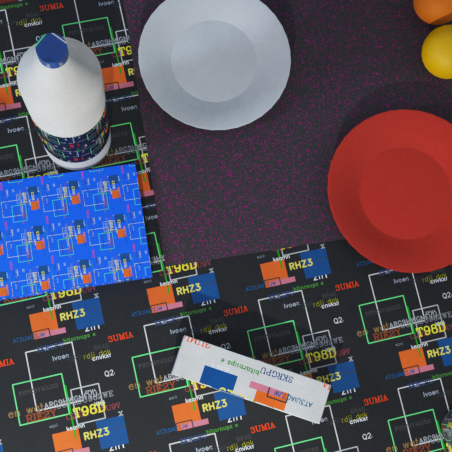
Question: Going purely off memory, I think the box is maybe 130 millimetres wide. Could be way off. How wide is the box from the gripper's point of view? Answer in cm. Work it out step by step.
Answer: Depth ≈ 104.7 cm
Opposite edges: (245, 398), (258, 360)
Span in pixels = √((258 − 245)² + (398 − 360)²) = 40 px
Focal length ≈ 860 px
Physical span = depth × span in pixels ÷ focal length = 104.7 × 40 ÷ 860 = 4.9 cm
